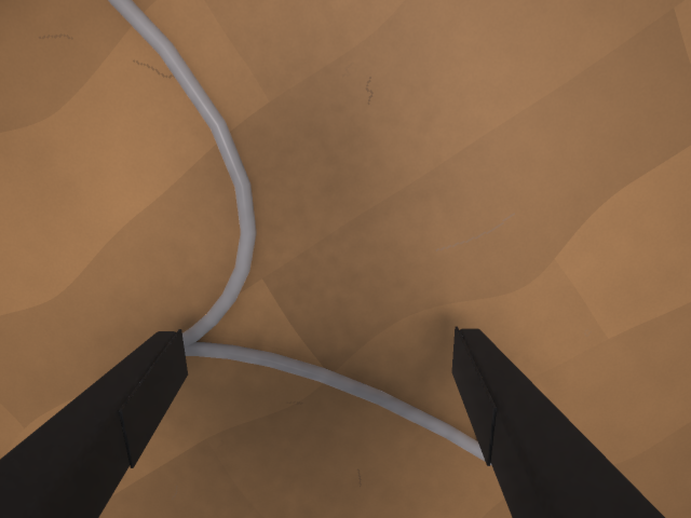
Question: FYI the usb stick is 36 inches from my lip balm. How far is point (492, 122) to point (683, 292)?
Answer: About 3.5 inches.

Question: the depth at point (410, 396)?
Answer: About 6.6 inches.

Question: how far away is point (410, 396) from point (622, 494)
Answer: About 3.7 inches.

